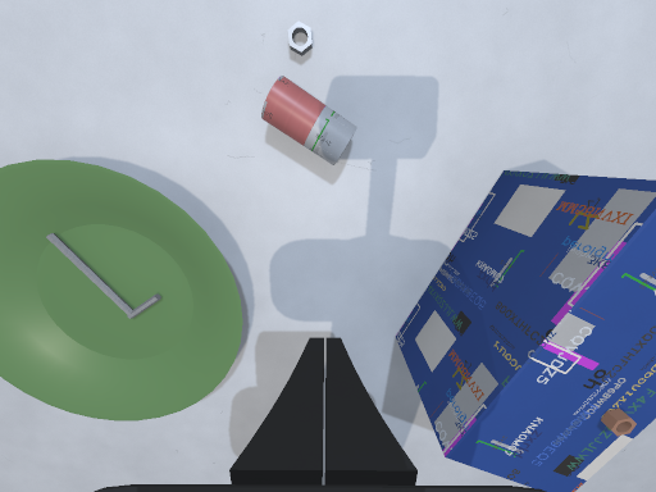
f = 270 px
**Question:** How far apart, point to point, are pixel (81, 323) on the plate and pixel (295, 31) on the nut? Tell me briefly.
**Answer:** Roughly 25.5 cm in a straight line.

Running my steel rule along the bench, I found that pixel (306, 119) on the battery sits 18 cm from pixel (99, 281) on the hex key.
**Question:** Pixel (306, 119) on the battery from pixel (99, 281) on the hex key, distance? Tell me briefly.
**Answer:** From what you told me, 18 cm.

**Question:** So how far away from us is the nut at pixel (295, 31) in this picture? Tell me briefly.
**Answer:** Depth: 15 cm.

